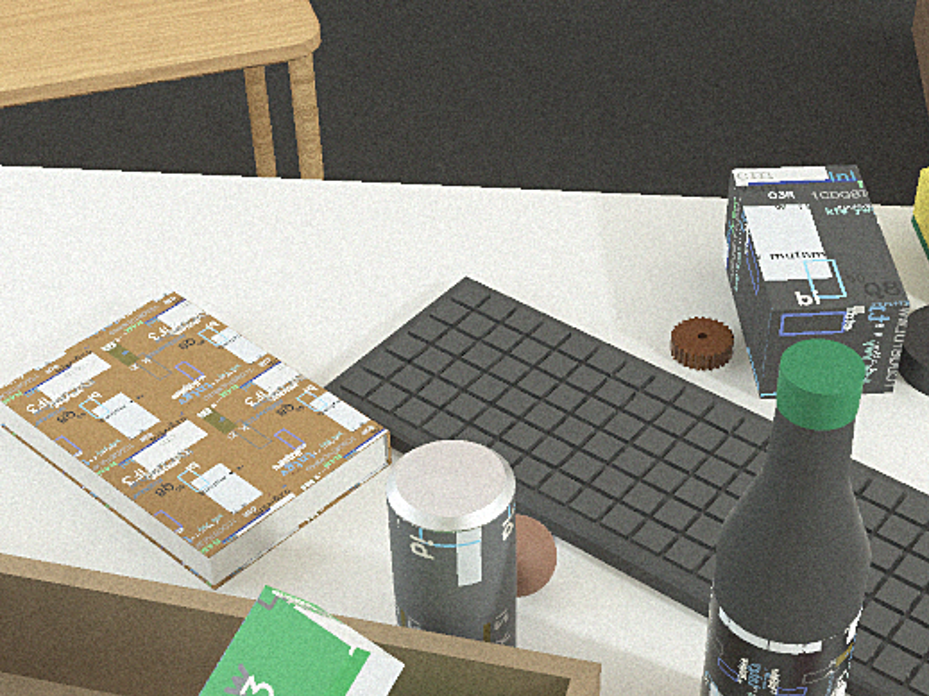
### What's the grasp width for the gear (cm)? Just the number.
3.5

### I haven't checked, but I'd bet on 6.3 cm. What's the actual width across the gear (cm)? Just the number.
3.5

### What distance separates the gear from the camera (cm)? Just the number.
94.4

